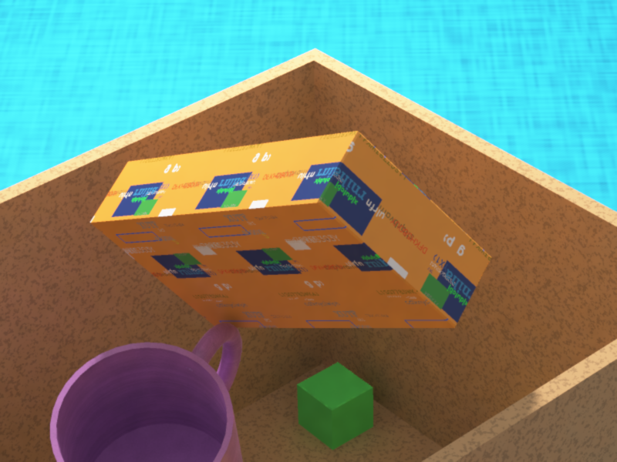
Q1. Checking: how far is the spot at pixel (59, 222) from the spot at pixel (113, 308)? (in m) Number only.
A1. 0.075

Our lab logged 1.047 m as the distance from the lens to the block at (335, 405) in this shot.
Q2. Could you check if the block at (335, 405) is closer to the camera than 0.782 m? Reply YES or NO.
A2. NO

